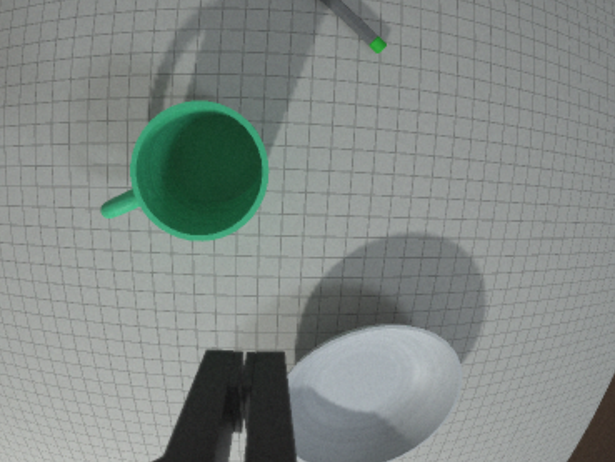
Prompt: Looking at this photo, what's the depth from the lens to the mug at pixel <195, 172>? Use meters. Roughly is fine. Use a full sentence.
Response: Seen from the camera, the mug at pixel <195, 172> lies at a depth of 0.25 metres.

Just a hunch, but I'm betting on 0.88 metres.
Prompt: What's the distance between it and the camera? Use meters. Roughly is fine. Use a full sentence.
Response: Seen from the camera, the mug at pixel <195, 172> lies at a depth of 0.25 metres.

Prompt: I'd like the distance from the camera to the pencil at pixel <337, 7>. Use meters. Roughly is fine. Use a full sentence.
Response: The range from the camera to the pencil at pixel <337, 7> is 0.22 metres.

